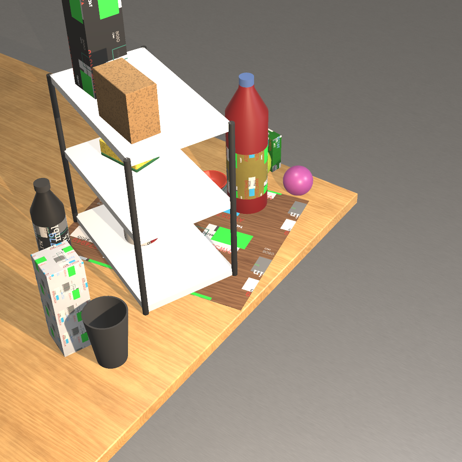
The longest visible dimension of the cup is 0.13 m.
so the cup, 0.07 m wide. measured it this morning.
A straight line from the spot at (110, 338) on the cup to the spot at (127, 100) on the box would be 0.4 m long.
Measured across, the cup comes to 0.07 m.
